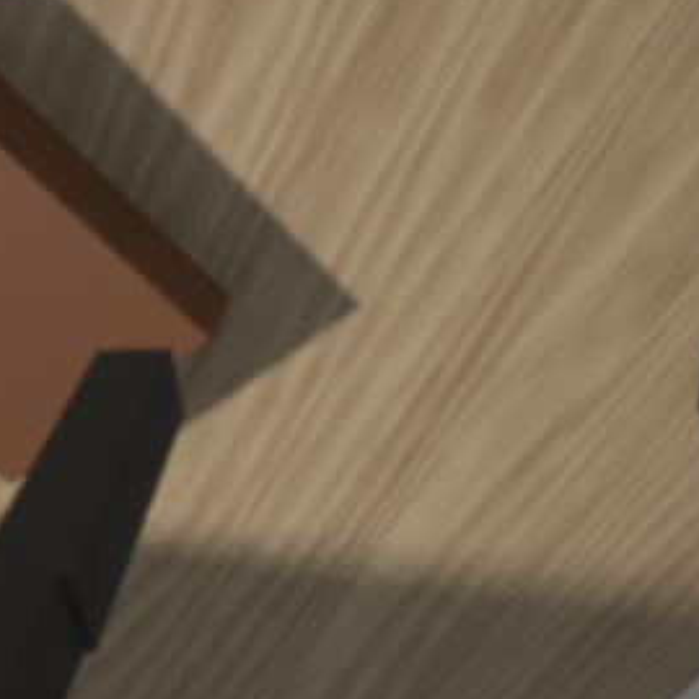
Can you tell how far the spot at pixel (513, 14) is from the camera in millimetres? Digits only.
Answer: 198
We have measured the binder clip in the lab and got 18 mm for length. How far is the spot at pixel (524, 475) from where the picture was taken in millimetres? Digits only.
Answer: 276
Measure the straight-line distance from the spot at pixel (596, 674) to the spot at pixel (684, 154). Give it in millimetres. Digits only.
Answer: 208
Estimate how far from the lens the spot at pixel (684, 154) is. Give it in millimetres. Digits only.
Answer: 213
